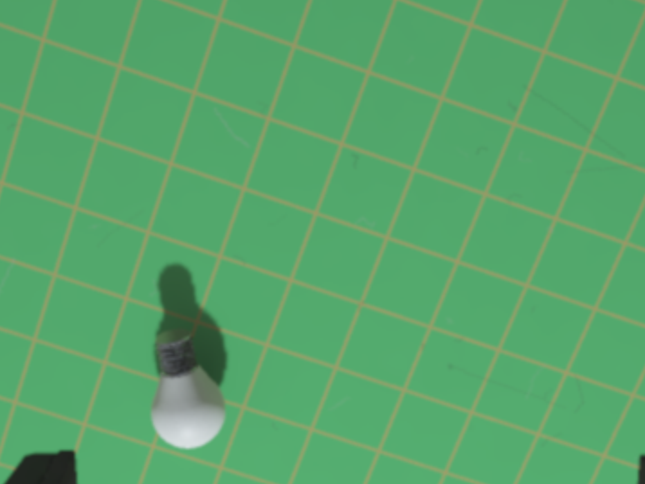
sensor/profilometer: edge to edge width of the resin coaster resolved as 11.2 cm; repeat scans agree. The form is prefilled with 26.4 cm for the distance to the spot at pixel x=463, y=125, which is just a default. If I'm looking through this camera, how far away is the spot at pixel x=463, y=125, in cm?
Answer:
About 34.3 cm
